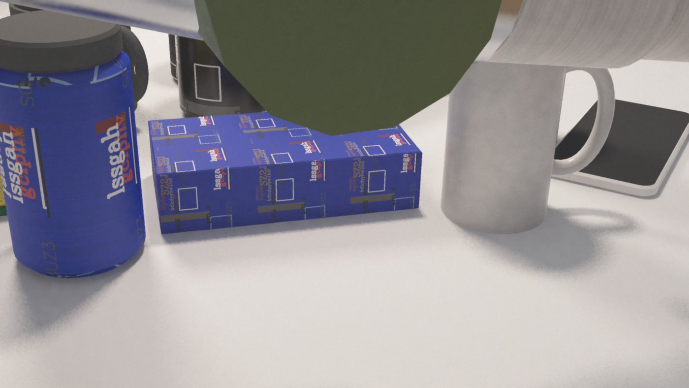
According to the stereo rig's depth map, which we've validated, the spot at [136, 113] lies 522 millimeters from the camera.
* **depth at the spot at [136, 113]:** 522 millimeters
